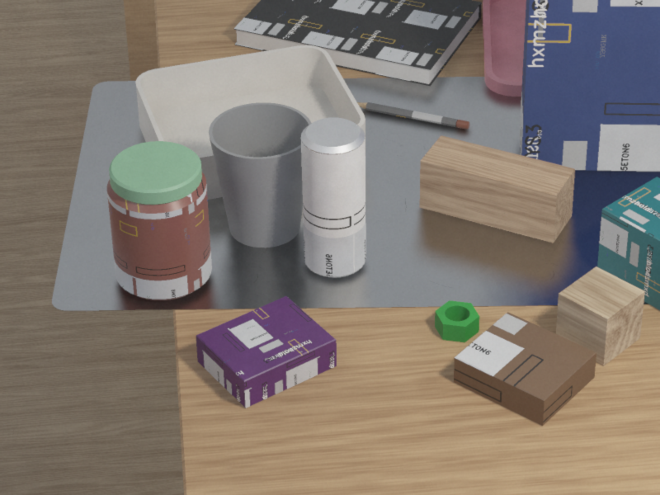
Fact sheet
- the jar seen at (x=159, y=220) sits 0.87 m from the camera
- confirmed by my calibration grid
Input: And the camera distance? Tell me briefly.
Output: The camera is separated from the jar seen at (x=159, y=220) by 0.87 m.
